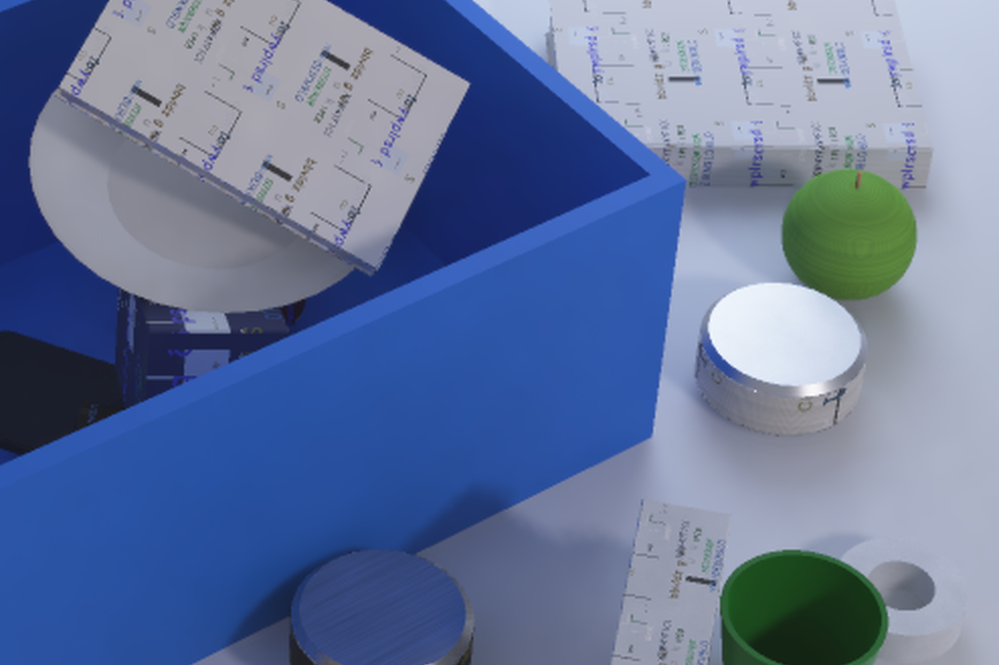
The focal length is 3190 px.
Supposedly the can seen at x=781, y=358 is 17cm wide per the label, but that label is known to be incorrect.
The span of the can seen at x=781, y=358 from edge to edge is 8cm.
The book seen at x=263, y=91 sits 154cm from the camera.
